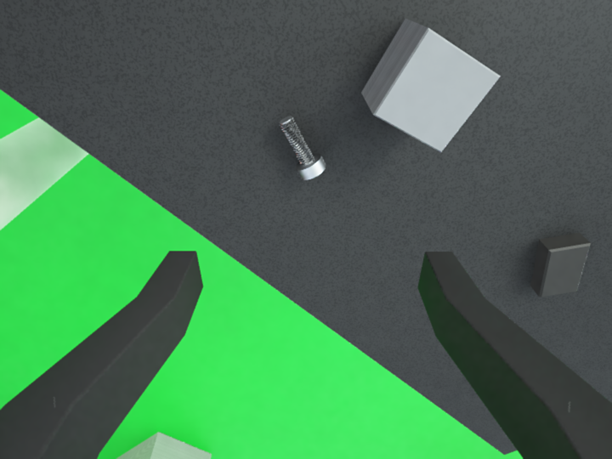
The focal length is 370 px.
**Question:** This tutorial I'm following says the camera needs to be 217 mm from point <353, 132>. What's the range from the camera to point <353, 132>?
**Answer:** 242 mm from the camera.

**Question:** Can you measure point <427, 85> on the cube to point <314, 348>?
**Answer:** That's roughly 1237 mm.

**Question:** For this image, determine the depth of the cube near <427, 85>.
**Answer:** About 183 mm.

